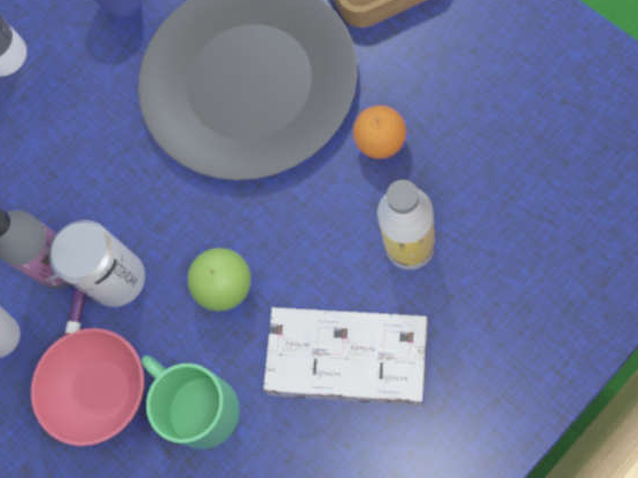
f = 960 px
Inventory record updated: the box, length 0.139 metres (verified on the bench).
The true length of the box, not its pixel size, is 0.139 metres.
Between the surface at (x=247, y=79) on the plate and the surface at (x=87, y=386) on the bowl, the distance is 0.34 metres.
